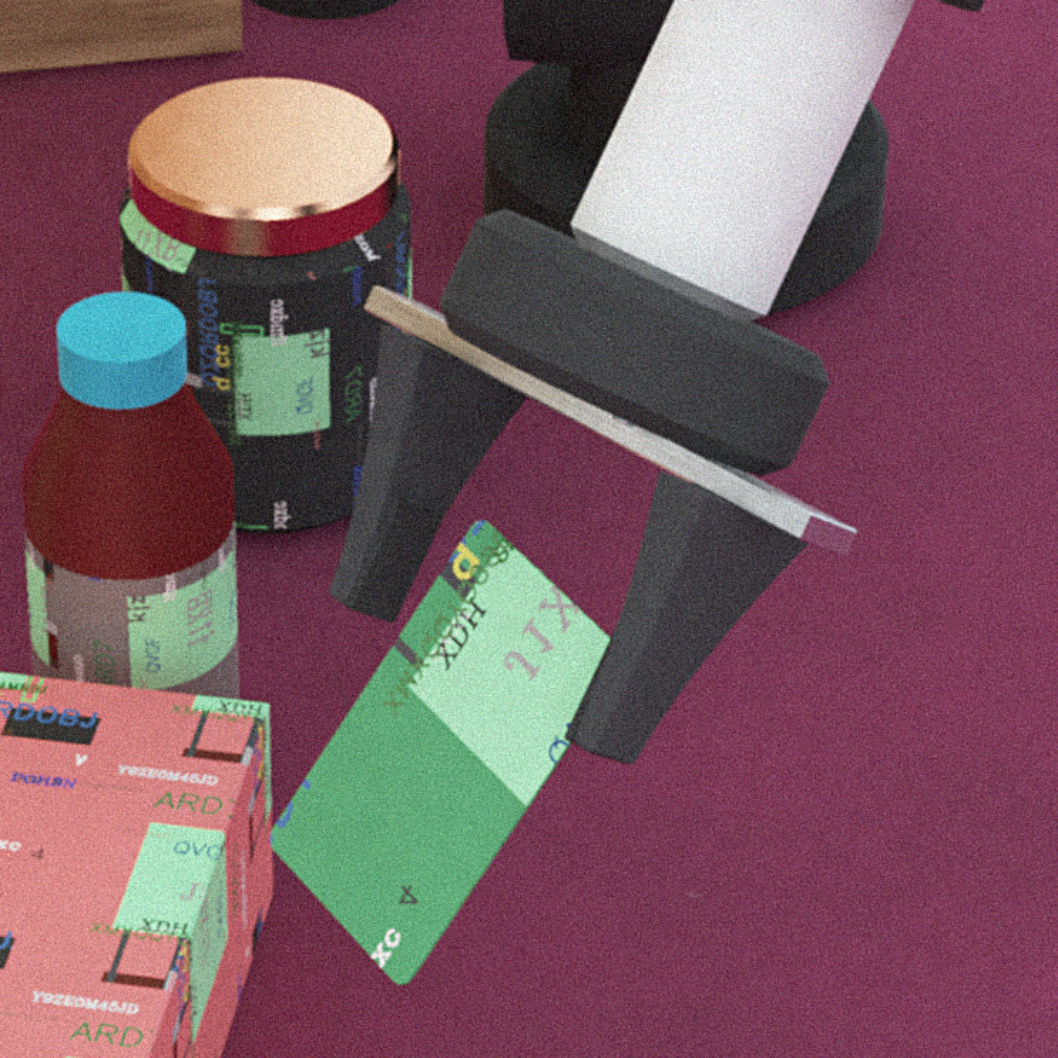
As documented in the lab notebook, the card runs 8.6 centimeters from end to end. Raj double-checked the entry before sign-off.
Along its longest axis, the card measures 8.6 centimeters.
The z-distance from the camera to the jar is 112.9 centimeters.
